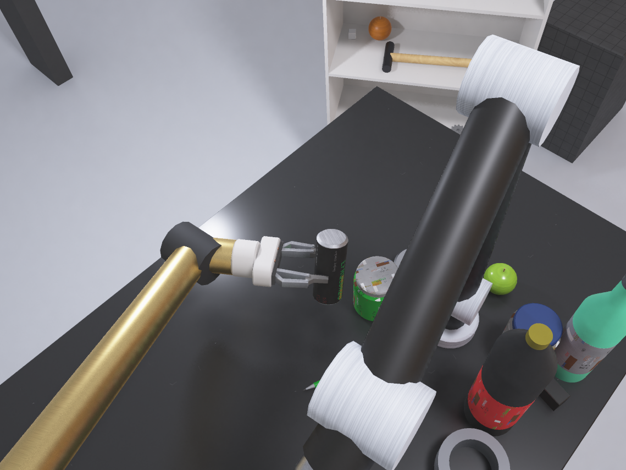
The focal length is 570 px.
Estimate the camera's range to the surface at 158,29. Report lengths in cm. 265.9 centimeters
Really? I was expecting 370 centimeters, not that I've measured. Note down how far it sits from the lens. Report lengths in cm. 265.9 centimeters
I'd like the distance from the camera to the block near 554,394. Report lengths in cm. 94.6 centimeters
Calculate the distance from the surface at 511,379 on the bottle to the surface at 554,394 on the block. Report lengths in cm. 24.6 centimeters
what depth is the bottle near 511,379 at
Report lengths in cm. 75.7 centimeters
